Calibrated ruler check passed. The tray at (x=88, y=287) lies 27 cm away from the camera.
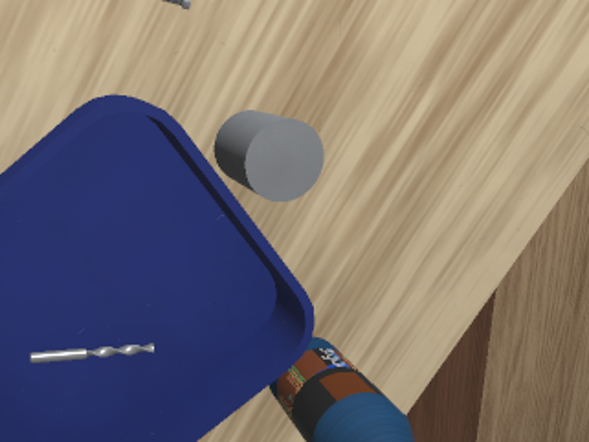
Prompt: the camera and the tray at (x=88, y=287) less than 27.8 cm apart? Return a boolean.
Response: true

